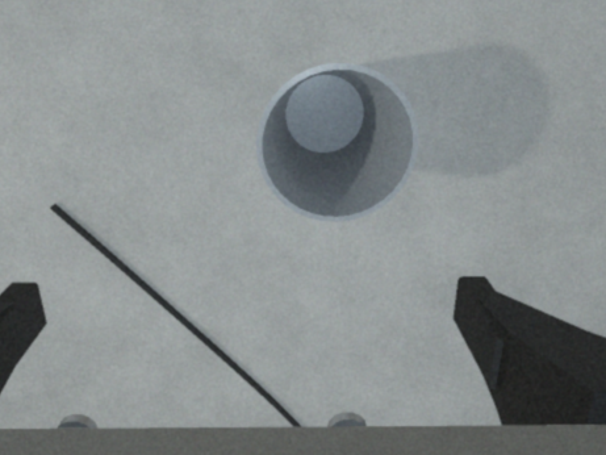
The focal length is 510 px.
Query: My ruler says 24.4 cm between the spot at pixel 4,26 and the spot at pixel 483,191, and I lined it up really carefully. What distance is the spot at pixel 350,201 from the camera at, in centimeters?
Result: 20.7 cm
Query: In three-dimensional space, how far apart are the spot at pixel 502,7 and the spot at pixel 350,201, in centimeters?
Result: 11.6 cm
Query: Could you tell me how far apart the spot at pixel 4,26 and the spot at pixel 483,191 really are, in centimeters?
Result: 24.4 cm
